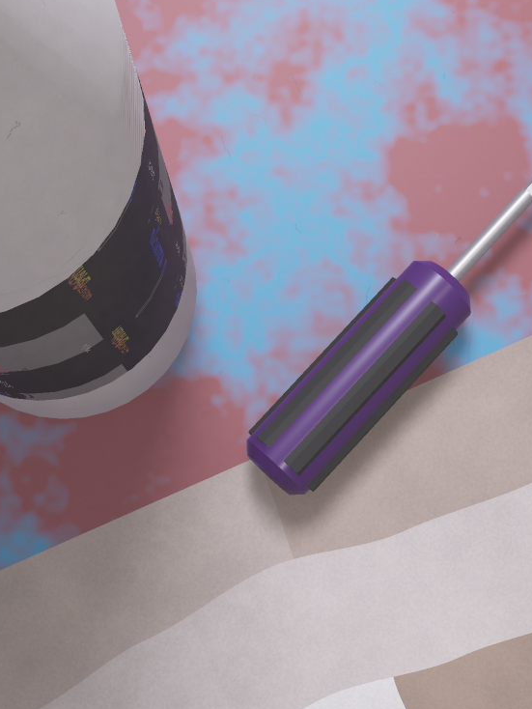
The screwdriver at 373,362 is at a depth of 40.5 centimeters.
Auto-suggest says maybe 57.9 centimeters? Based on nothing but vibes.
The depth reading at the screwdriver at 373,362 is 40.5 centimeters.
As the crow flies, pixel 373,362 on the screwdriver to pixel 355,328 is 1.2 centimeters.
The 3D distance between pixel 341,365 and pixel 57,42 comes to 18.9 centimeters.
